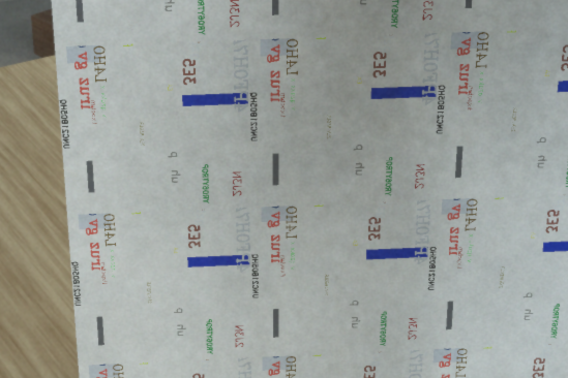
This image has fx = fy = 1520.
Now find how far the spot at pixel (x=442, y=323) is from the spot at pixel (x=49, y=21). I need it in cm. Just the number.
109.2
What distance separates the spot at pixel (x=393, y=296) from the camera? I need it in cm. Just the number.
45.9
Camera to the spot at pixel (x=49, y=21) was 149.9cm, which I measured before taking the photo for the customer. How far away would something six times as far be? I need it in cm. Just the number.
899.4
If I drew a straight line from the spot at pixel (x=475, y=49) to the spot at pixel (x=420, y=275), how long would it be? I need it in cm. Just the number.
7.4
